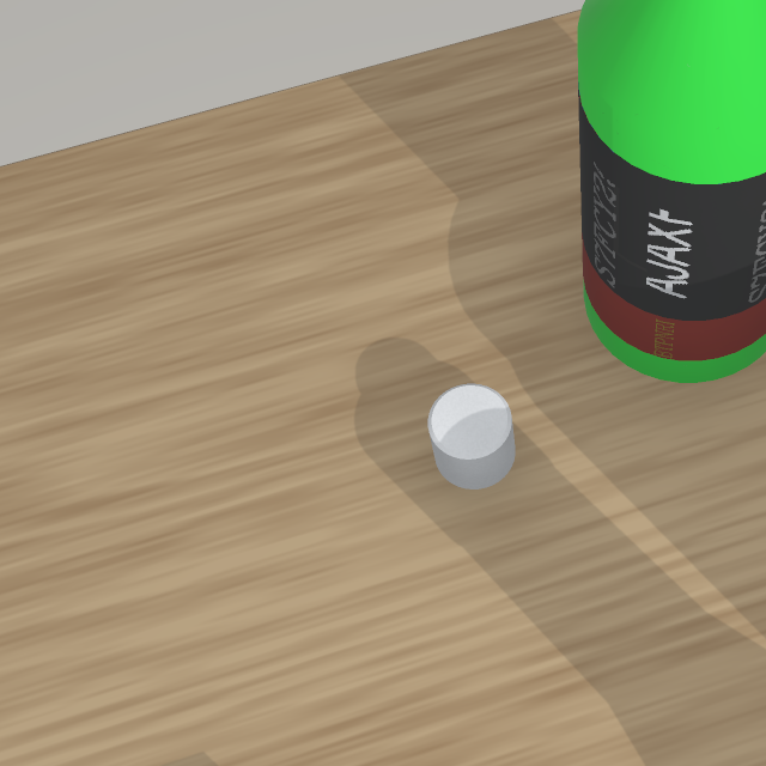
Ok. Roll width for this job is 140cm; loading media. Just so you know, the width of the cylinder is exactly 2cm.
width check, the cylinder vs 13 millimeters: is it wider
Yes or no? Yes
